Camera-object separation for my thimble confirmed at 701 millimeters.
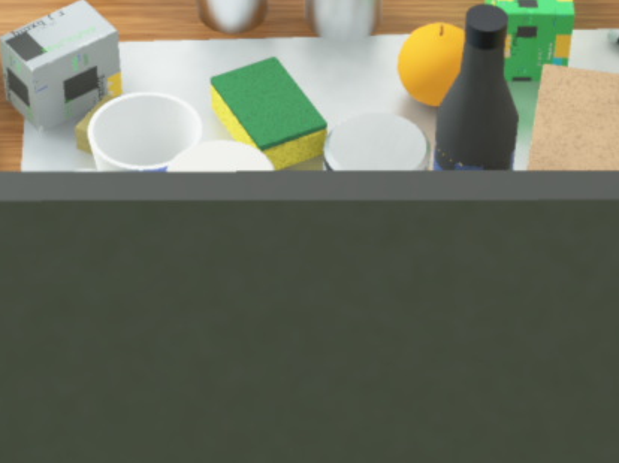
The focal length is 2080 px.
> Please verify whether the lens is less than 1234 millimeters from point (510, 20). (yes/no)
no
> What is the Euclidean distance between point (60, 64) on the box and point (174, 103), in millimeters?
122 millimeters
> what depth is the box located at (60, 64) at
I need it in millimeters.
1666 millimeters
